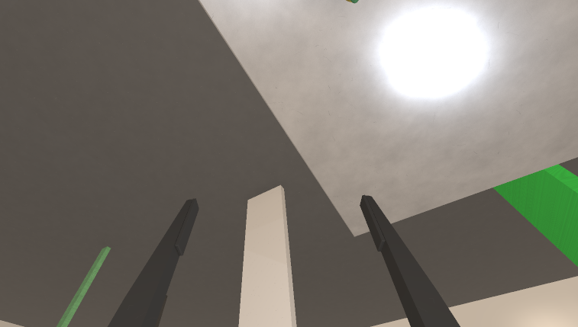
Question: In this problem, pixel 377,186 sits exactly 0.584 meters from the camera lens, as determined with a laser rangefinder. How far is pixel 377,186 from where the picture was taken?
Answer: 0.584 meters

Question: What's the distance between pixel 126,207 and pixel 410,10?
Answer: roughly 2.406 meters

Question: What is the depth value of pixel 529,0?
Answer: roughly 0.371 meters

